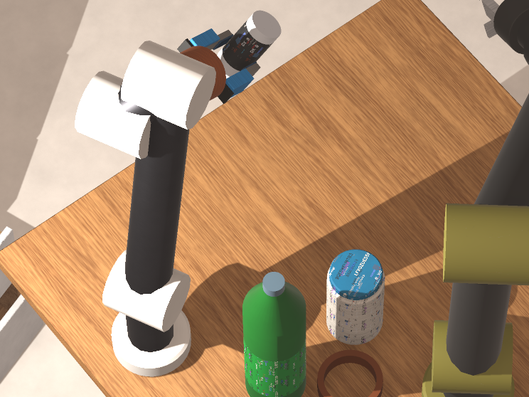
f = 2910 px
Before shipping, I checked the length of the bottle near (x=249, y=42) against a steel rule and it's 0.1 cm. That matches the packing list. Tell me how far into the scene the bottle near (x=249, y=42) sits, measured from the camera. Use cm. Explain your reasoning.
0.1 cm can't be right, so I'll go by the picture.
Real size: about 10.1 cm
Edges: (225, 70), (273, 16)
Size in the image = sqrt((273 - 225)^2 + (70 - 16)^2) = 72 px
Distance from the camera = focal length * real size / size in the image = 2910 * 10.1 / 72 = 408.2 cm
